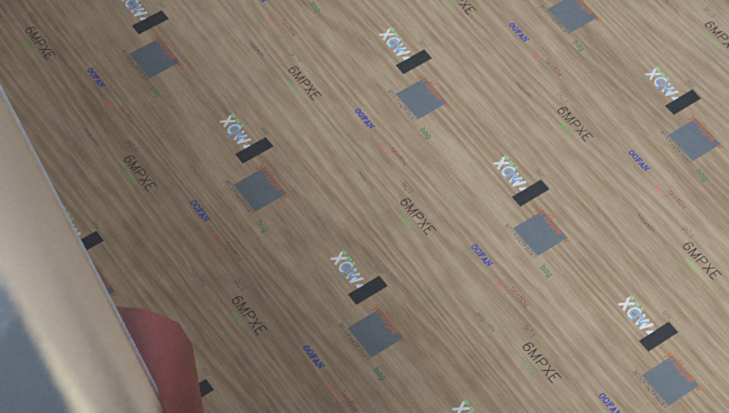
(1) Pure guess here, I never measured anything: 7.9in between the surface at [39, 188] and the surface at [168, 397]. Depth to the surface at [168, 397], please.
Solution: Roughly 34.5in
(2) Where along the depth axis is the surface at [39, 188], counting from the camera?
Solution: Roughly 27.4in
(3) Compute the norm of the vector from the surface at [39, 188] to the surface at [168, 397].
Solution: Roughly 8.1in
